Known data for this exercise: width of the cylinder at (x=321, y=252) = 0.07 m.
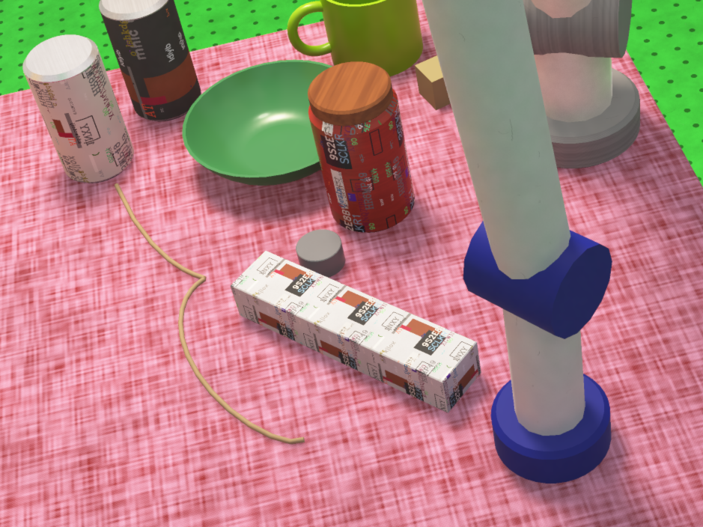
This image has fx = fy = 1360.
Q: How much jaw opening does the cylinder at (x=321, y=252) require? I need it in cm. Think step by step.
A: True span = 7.0 cm (from the question)
No estimate is needed, so the answer is 7.0 cm.
